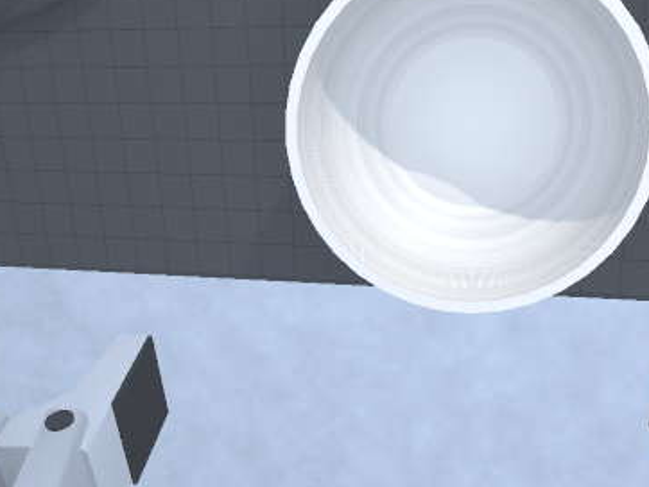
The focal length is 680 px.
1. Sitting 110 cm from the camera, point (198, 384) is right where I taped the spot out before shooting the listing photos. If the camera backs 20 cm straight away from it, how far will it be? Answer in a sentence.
That comes to 130 cm.
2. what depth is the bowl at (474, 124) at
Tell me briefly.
19.4 cm.
